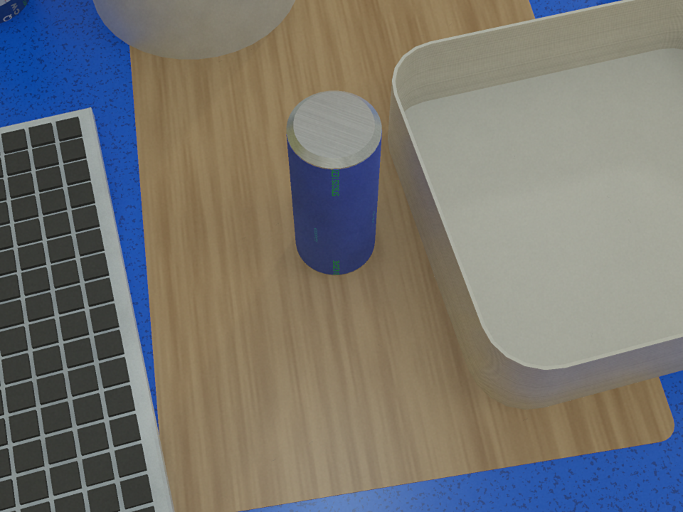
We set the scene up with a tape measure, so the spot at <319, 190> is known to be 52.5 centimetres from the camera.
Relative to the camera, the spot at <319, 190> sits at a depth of 52.5 centimetres.
